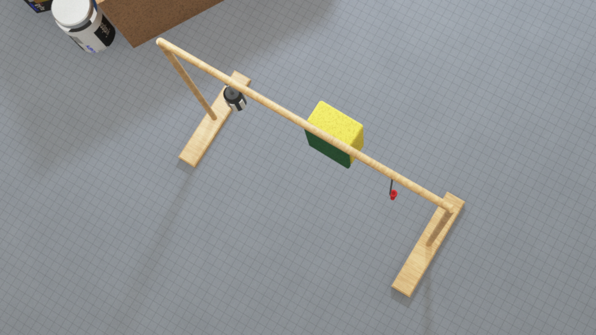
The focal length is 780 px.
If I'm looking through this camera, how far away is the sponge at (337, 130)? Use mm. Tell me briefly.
About 851 millimeters from the camera.
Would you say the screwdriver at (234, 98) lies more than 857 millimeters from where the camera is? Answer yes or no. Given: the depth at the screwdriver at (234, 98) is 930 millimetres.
Yes
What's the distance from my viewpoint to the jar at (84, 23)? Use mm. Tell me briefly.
1148 millimeters.
